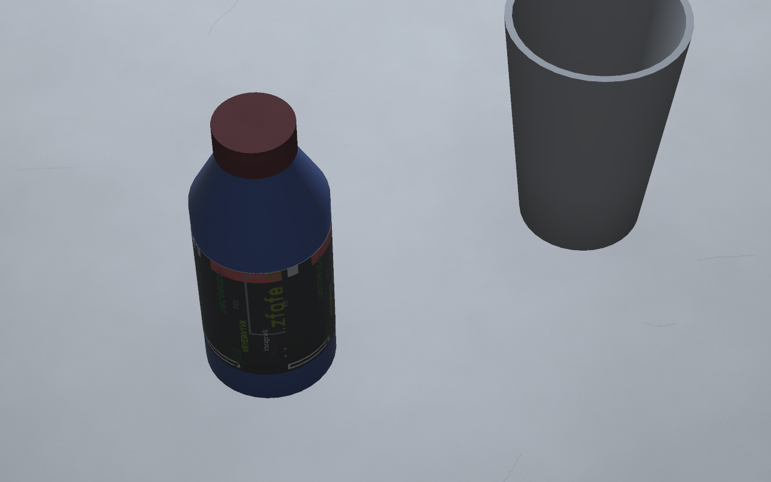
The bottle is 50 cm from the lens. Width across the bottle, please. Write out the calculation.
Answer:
Distance ≈ 50.0 cm (given)
Endpoints: (193, 248), (332, 241)
Apparent size = √((332 − 193)² + (248 − 241)²) = 139 px
Focal length ≈ 1900 px
Physical size = distance × apparent size ÷ focal length = 50.0 × 139 ÷ 1900 = 3.7 cm
